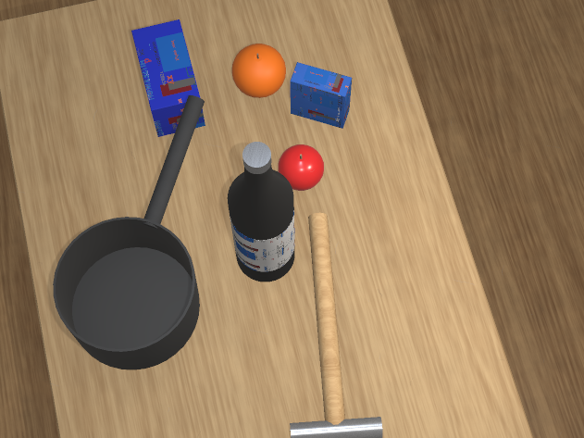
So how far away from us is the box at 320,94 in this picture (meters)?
1.4
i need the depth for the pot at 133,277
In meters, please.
1.4
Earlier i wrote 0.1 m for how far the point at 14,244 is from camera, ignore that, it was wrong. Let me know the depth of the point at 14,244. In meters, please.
2.3
